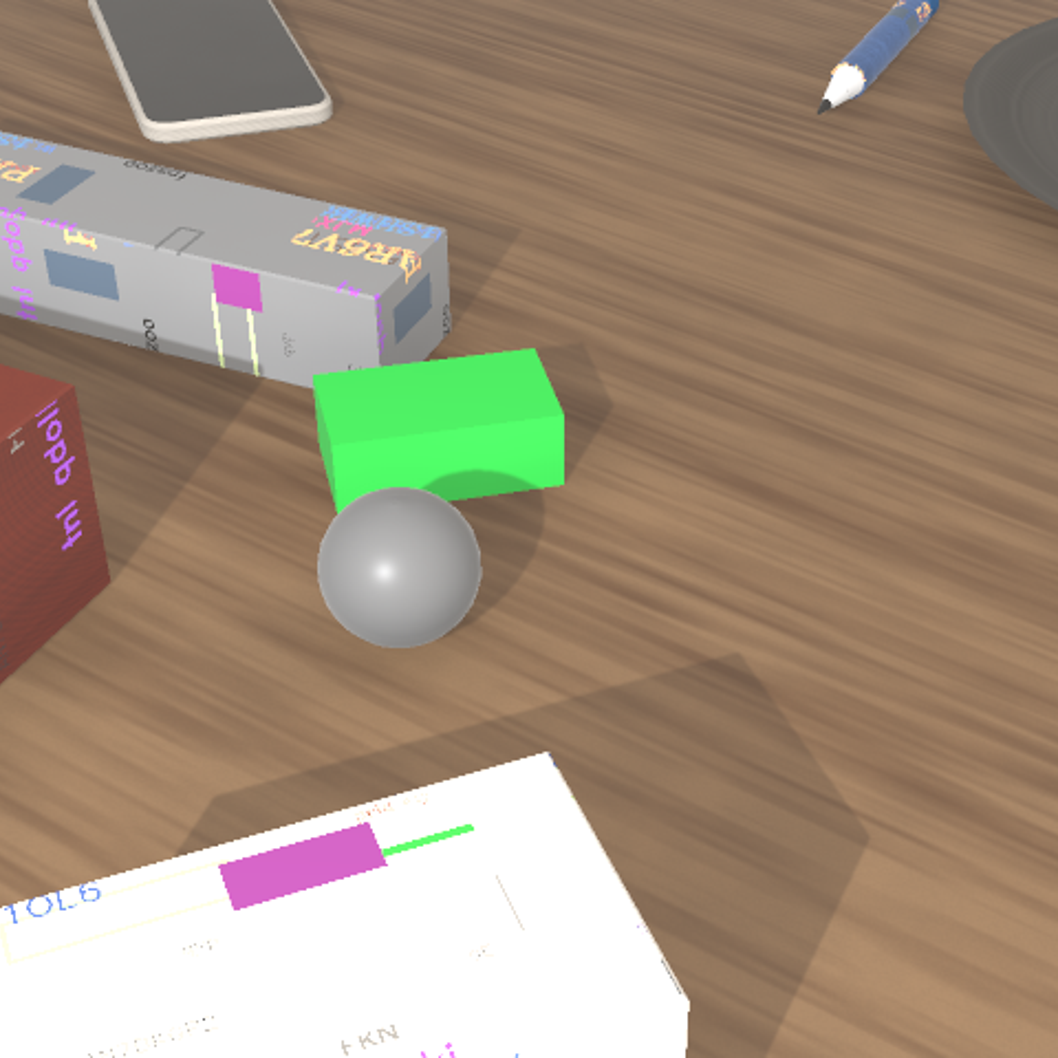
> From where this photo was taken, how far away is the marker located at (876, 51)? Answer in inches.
29.9
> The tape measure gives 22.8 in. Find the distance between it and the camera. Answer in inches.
22.8
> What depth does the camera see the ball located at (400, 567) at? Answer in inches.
13.4
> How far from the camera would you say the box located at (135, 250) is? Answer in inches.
16.6
